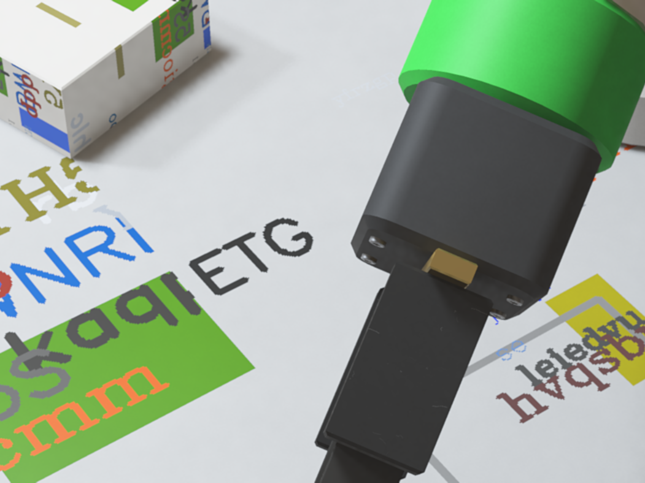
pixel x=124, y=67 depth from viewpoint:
80.7 centimetres
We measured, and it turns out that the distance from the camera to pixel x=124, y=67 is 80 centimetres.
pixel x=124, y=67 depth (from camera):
80 centimetres
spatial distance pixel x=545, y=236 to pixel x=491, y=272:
1.8 centimetres
